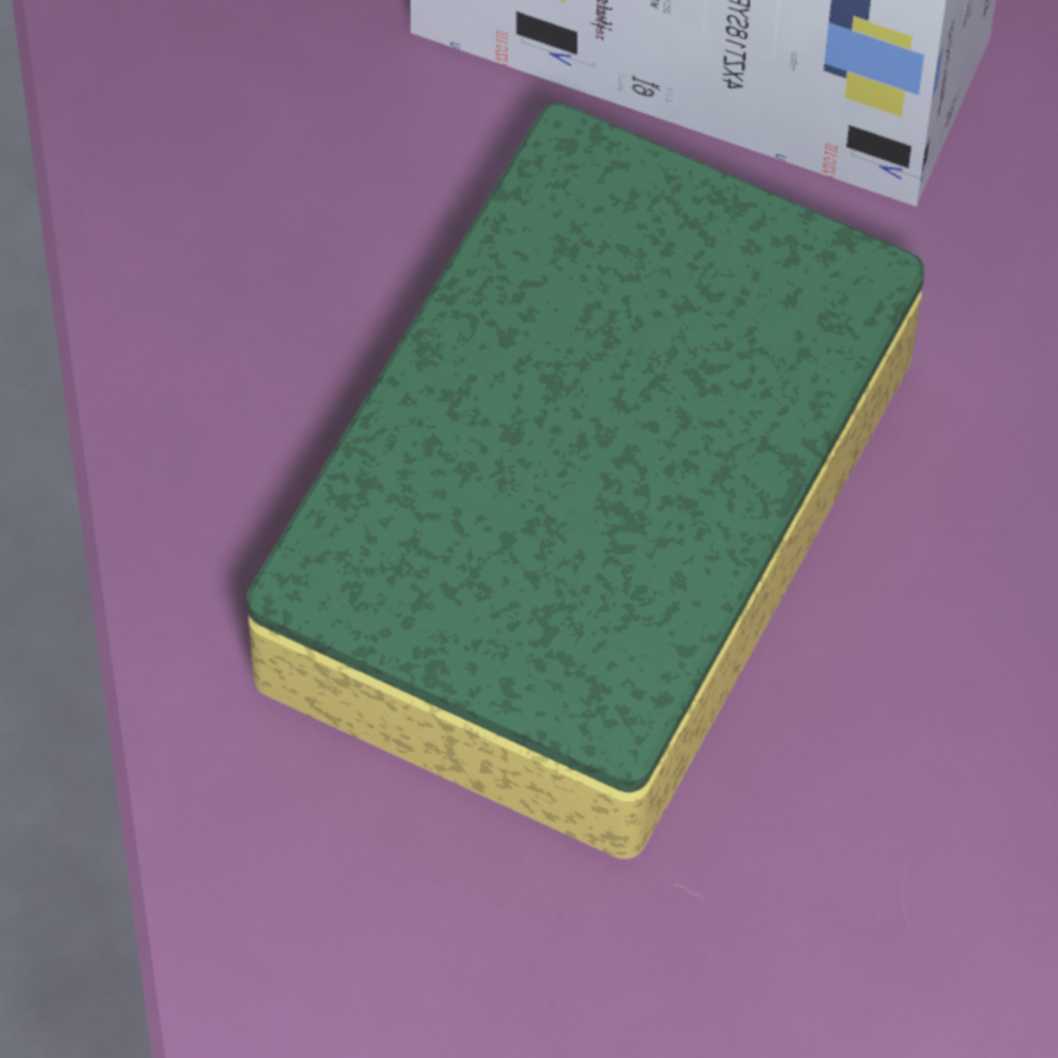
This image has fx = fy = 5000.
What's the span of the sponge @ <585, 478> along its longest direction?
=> About 110 mm.
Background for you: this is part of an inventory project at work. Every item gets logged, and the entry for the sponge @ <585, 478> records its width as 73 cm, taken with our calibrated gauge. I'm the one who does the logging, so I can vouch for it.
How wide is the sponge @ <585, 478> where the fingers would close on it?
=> Roughly 73 mm. The 73 cm figure must have the wrong number or unit.
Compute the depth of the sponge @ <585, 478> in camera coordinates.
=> About 786 mm.
